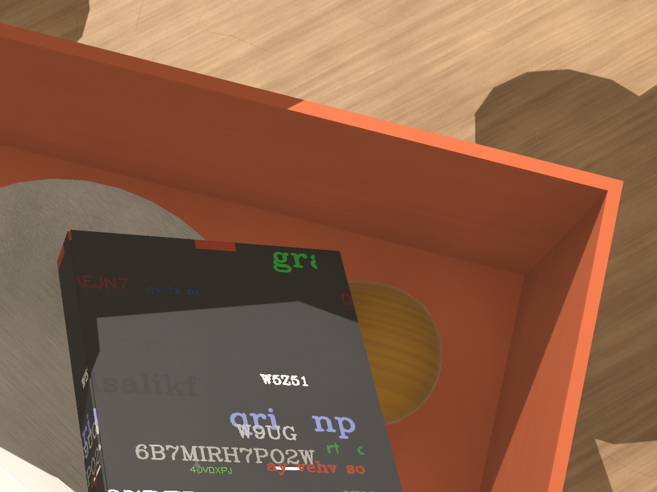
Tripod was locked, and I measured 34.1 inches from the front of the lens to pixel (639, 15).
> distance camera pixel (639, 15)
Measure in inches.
34.1 inches
